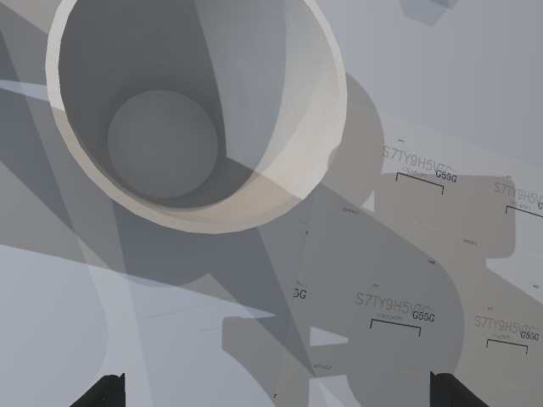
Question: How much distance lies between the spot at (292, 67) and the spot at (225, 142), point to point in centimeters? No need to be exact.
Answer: 8 cm

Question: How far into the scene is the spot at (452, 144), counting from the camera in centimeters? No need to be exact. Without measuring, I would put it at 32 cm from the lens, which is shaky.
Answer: 30 cm

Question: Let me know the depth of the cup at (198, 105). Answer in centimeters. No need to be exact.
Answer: 24 cm

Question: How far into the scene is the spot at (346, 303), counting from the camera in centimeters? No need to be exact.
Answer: 27 cm

